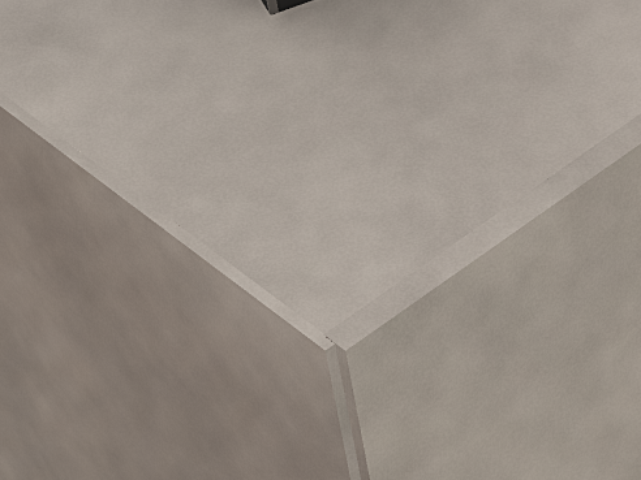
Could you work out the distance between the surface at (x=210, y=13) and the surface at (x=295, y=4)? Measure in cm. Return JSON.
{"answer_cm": 2.7}
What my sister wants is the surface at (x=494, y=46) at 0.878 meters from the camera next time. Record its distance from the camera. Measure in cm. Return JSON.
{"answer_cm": 92.9}
